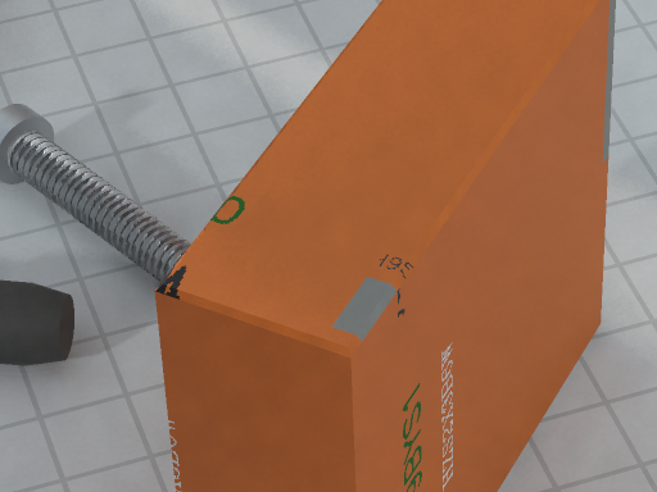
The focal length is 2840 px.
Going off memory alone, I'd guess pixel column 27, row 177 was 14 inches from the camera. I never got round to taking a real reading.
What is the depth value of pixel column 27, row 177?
It's about 18.1 inches away.

